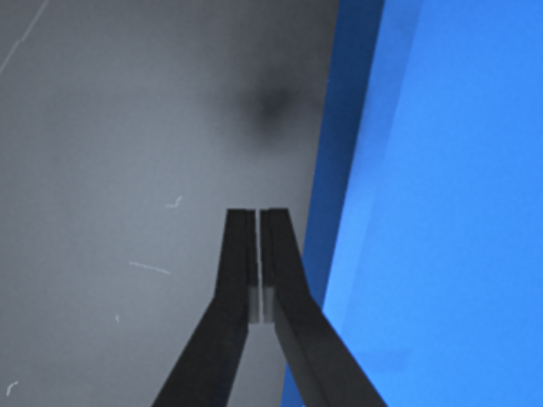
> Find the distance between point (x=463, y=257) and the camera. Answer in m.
The camera is separated from point (x=463, y=257) by 0.17 meters.
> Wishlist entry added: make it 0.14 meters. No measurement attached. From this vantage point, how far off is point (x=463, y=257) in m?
Point (x=463, y=257) sits 0.17 meters from the camera.
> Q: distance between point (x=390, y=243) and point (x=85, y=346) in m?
Taking depth into account, point (x=390, y=243) and point (x=85, y=346) are 0.126 meters apart.
